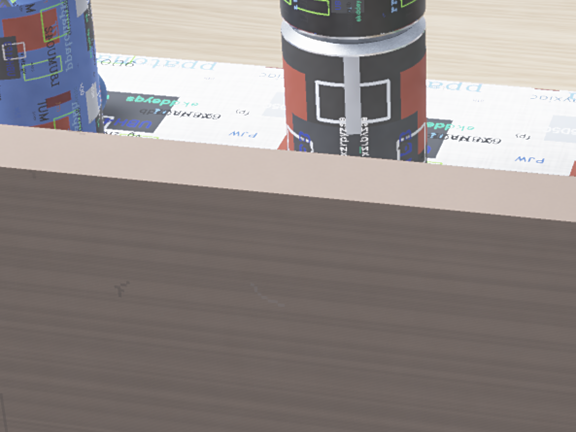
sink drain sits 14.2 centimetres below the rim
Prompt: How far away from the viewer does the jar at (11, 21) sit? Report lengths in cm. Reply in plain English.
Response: 100.5 centimetres, roughly.

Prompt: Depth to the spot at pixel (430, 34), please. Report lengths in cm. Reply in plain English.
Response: The spot at pixel (430, 34) sits about 344.9 centimetres away.

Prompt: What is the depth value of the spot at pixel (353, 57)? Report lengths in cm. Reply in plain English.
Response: Close to 99.1 centimetres.

